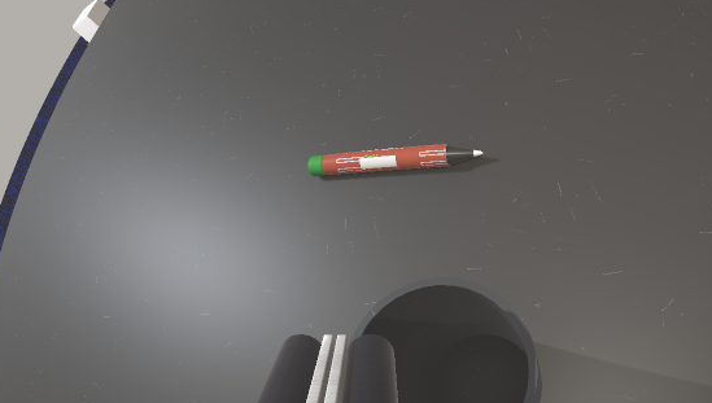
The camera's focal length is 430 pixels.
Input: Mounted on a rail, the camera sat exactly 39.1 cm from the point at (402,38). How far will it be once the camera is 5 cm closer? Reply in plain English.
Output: That would be 34.1 cm.
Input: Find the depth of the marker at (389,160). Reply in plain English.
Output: That's 31.3 cm.
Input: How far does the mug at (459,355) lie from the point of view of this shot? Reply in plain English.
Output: That's 23.9 cm.
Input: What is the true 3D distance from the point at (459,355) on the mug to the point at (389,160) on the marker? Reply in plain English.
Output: Straight line: 14.7 cm.
